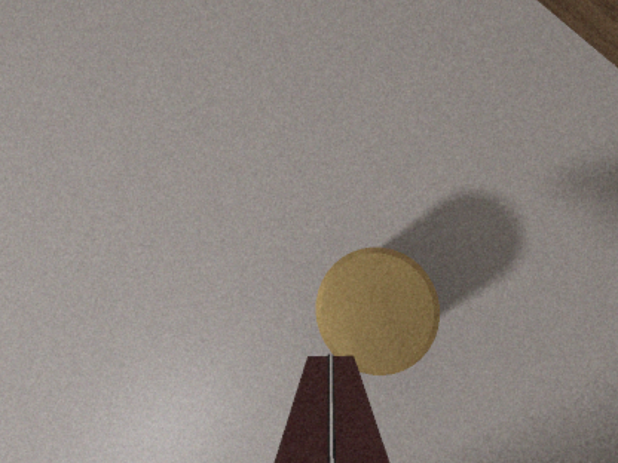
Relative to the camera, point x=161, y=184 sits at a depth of 0.38 m.
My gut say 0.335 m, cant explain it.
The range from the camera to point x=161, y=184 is 0.38 m.
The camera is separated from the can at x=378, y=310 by 0.214 m.
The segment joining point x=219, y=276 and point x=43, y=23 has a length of 0.391 m.
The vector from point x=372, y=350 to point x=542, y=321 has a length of 0.177 m.
